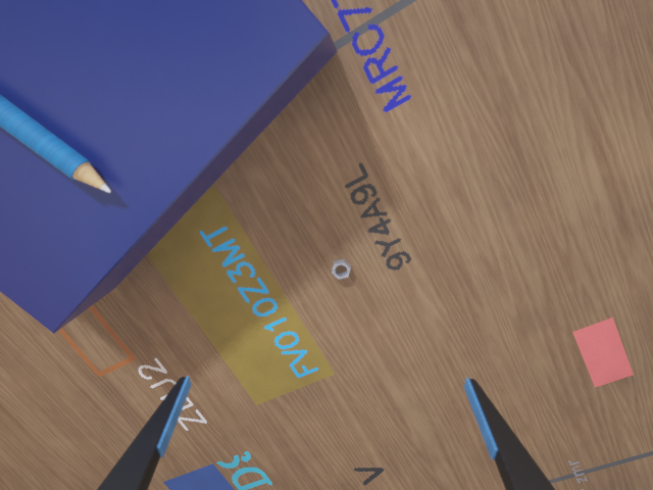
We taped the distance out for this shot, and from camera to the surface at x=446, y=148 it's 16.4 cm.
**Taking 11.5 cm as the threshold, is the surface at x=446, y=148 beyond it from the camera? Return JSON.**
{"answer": true}

